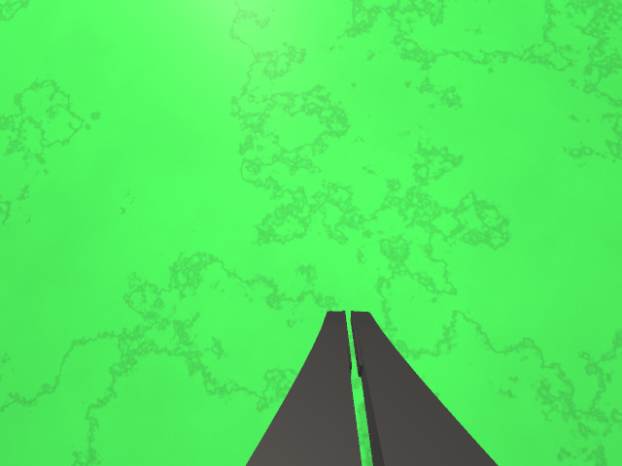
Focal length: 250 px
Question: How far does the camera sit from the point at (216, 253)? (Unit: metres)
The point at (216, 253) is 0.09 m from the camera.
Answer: 0.09 m.

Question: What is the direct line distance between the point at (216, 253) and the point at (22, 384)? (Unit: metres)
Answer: 0.085 m.

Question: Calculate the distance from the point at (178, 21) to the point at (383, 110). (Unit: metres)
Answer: 0.092 m.

